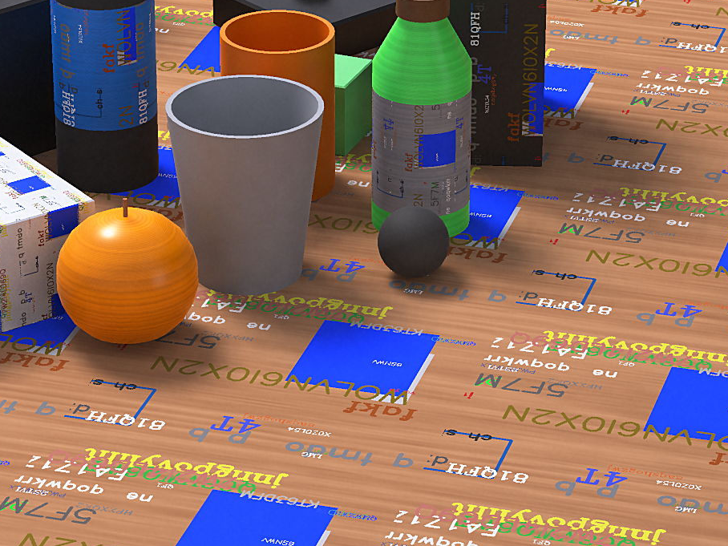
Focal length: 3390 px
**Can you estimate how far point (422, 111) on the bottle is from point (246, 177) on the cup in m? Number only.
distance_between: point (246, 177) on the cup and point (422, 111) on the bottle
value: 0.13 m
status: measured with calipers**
0.13

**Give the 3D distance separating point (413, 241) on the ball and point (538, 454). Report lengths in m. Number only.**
0.21

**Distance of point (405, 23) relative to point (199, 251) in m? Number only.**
0.18

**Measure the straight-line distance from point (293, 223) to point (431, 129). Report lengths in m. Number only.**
0.11

